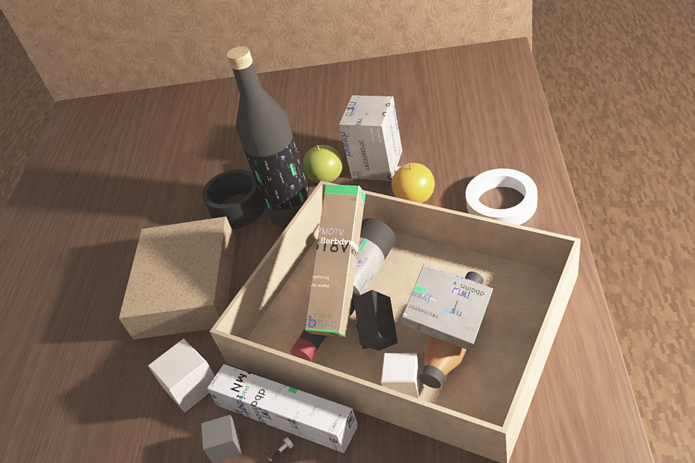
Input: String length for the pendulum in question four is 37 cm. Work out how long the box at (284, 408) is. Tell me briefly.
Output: I'd put the box at (284, 408) at 19.5 cm.
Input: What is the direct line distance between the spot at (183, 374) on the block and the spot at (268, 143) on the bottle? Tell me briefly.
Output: Roughly 34.1 cm.
